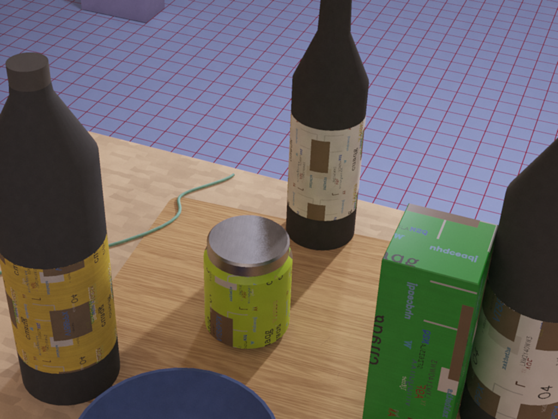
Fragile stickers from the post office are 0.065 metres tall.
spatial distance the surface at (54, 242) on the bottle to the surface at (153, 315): 0.221 metres
